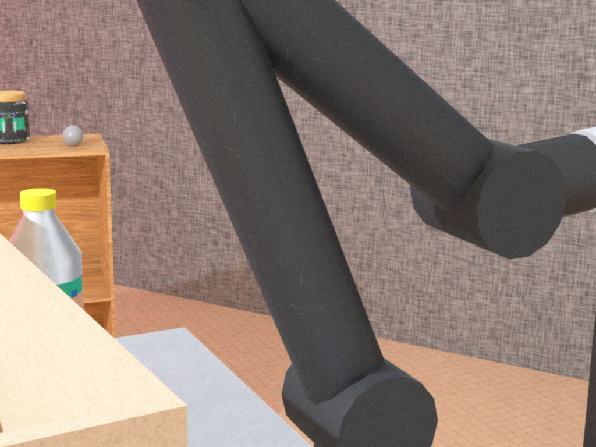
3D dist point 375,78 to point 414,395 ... 17.4 cm
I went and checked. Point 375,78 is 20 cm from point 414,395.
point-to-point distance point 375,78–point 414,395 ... 20 cm
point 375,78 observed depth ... 58.1 cm
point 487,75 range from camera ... 364.9 cm
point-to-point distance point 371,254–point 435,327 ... 39.5 cm
